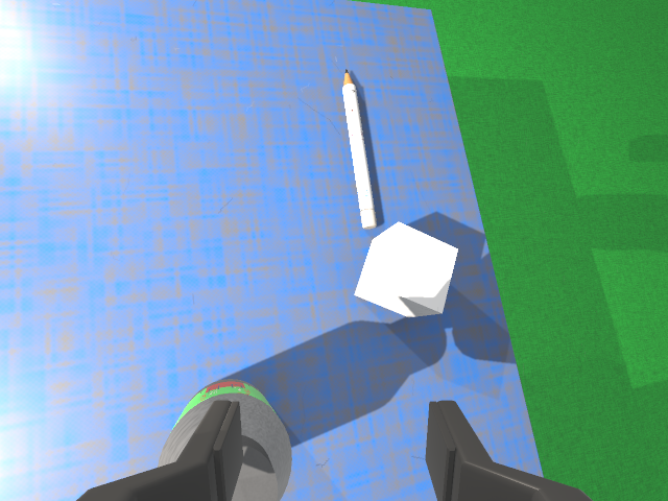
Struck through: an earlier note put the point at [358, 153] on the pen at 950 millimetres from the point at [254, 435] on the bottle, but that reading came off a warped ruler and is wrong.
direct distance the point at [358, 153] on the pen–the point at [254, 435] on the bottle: 191 millimetres
